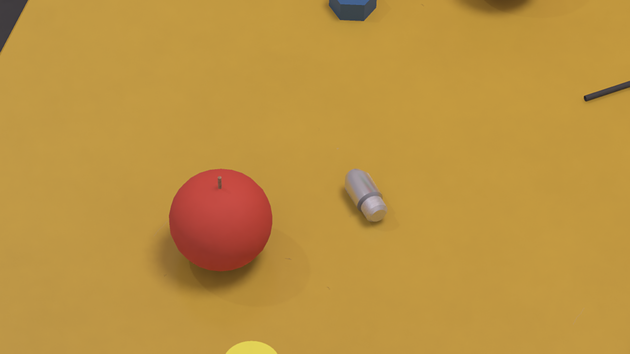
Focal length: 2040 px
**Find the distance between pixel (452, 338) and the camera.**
1.37 m.

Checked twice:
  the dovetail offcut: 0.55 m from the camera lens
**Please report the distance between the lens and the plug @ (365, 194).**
1.43 m.

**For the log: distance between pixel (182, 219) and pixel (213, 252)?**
0.03 m.

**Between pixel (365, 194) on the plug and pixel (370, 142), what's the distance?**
0.07 m.

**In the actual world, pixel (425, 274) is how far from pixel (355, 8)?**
0.26 m.

